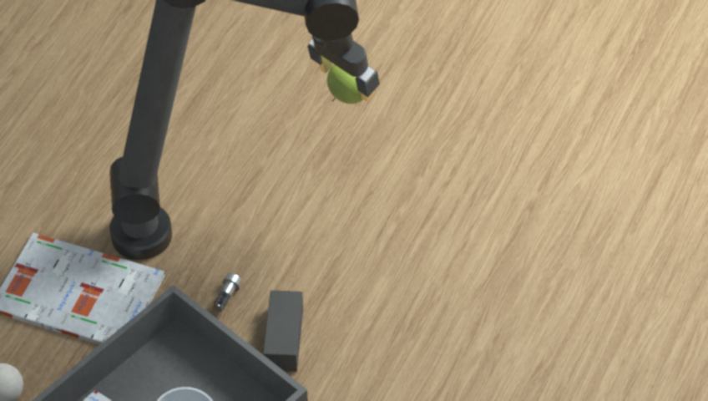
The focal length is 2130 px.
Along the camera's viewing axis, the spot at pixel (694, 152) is 3.69 m out.
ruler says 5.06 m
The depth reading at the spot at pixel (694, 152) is 5.06 m.
